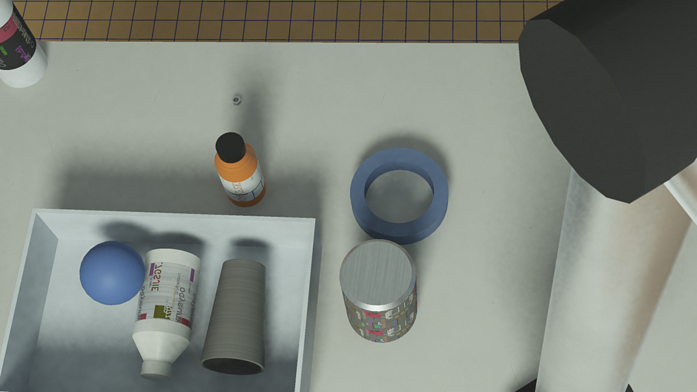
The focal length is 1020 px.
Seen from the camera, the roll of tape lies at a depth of 44.5 inches.
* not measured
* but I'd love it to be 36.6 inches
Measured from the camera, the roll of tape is 44.5 inches away.
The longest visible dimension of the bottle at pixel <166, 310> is 5.3 inches.
